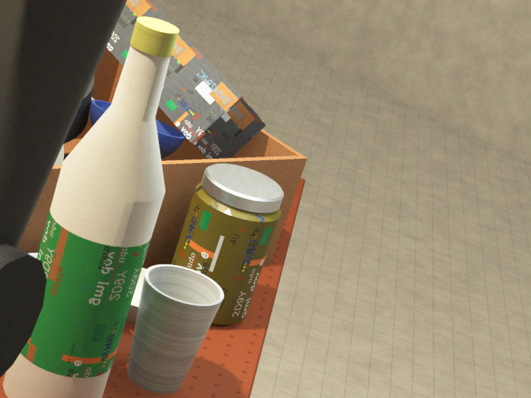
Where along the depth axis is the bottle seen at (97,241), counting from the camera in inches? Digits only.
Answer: 37.7
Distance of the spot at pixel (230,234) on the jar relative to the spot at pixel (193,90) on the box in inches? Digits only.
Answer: 8.1
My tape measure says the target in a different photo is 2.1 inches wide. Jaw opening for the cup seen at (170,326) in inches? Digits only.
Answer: 2.2
